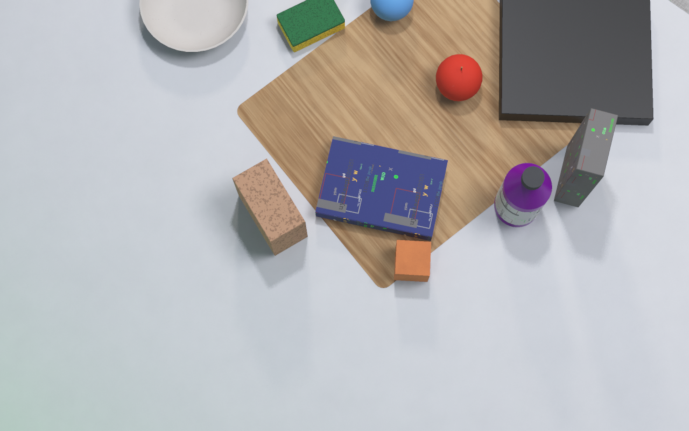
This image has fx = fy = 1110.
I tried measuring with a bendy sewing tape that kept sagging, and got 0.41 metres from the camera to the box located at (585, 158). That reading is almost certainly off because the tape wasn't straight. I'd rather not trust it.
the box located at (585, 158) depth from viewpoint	1.48 metres.
